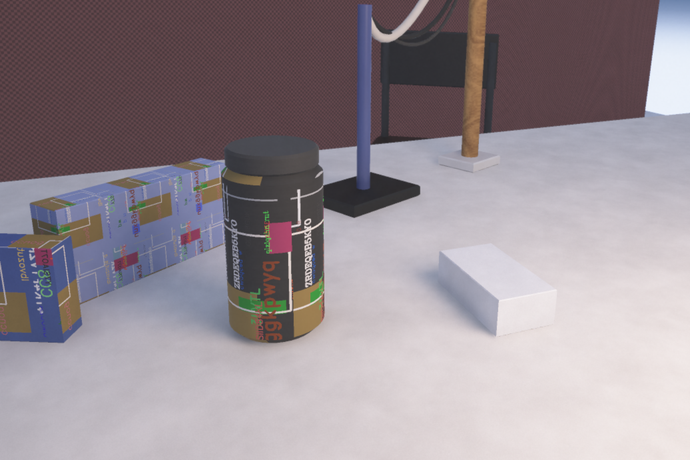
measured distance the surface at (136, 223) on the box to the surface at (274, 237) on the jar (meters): 0.186
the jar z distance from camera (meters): 0.472
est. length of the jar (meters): 0.157
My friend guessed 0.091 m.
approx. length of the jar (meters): 0.157
